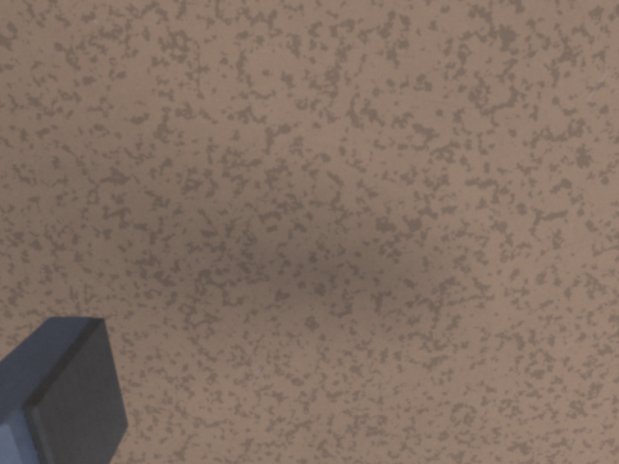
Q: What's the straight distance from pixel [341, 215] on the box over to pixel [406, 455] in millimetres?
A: 58 mm.
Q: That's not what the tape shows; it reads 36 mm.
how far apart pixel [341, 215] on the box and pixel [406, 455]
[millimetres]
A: 36 mm.
